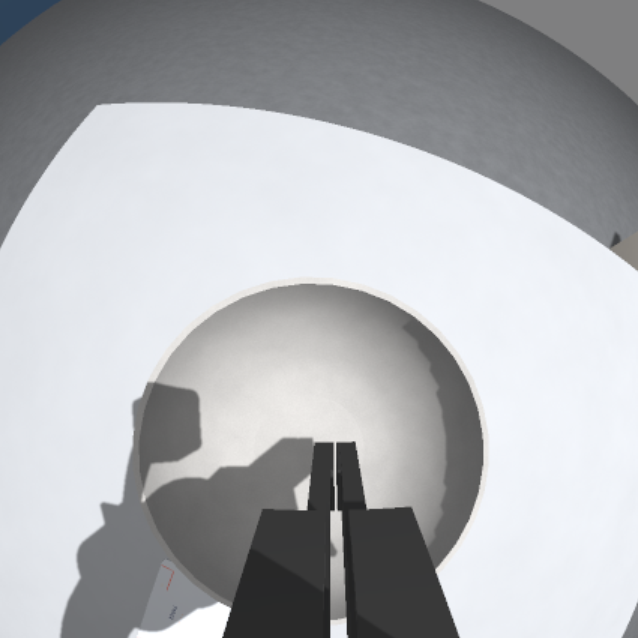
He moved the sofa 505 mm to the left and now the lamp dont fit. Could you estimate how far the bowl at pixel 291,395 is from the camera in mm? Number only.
168
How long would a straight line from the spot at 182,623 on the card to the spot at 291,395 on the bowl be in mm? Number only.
161
